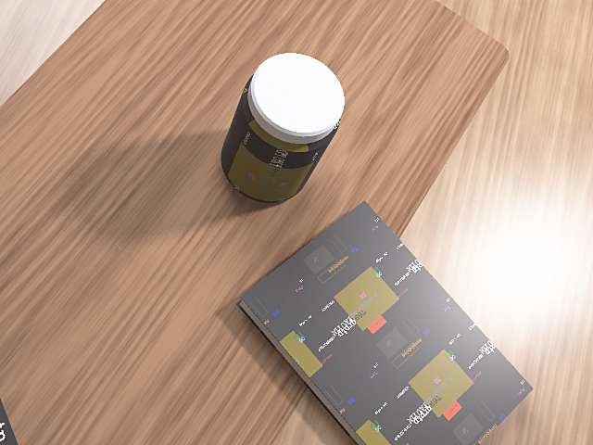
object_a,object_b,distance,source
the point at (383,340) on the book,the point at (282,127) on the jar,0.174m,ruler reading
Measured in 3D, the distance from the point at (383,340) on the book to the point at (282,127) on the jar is 0.174m.
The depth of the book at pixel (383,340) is 0.642m.
